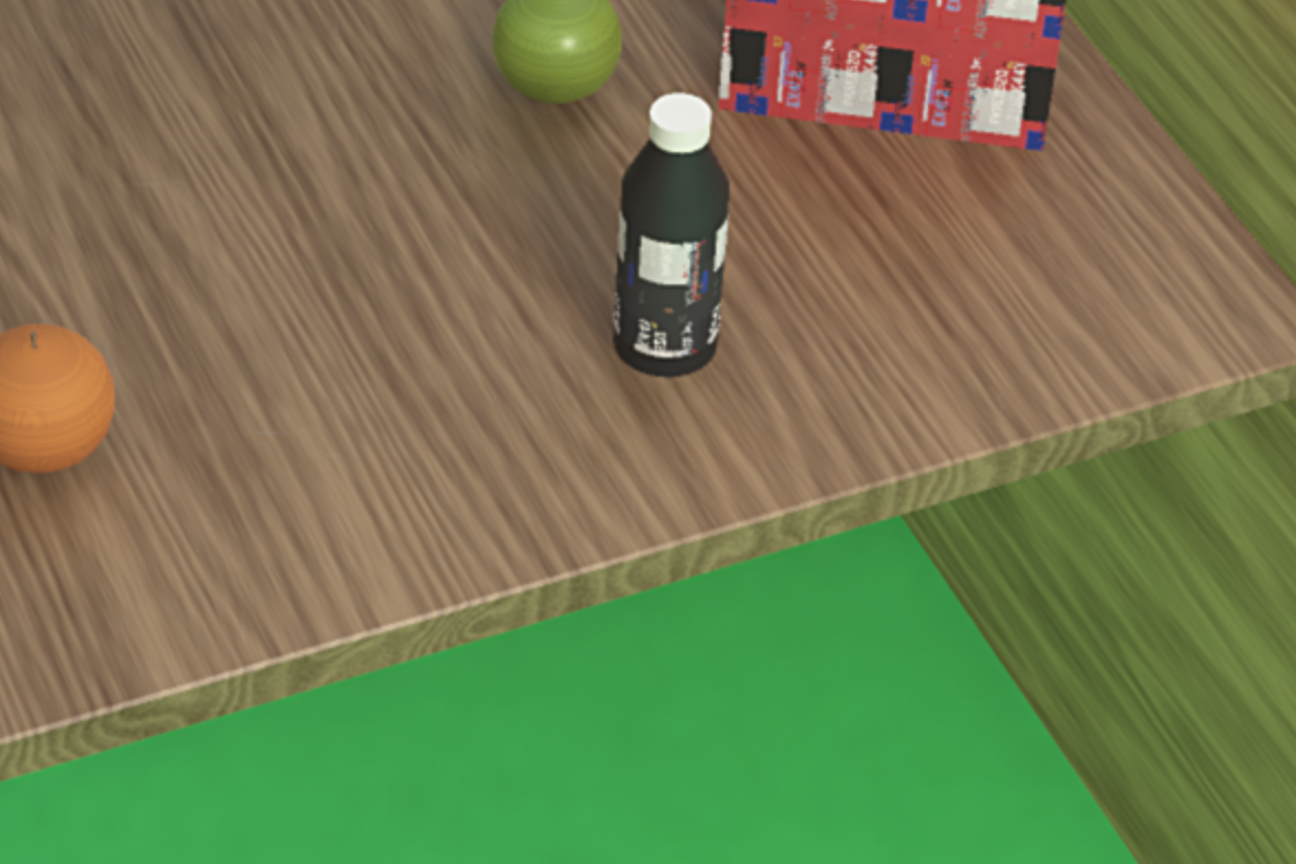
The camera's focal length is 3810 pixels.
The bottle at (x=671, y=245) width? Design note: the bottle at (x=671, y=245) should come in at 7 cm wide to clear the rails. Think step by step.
Distance from the camera ~ 192.2 cm
Edge pixels: (621, 233), (724, 238)
Span in the image = sqrt((724 - 621)**2 + (238 - 233)**2) = 103 px
Actual span = distance from the camera * span in the image / focal length = 192.2 * 103 / 3810 = 5.2 cm
